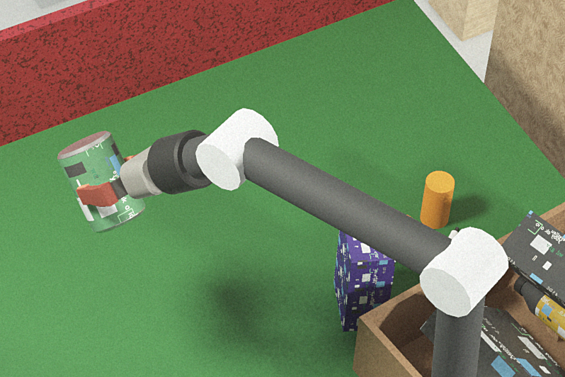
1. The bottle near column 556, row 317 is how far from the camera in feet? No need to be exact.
9 feet
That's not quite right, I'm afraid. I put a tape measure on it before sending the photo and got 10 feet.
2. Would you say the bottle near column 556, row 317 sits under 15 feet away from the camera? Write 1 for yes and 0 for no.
1
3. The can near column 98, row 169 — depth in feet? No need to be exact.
9 feet
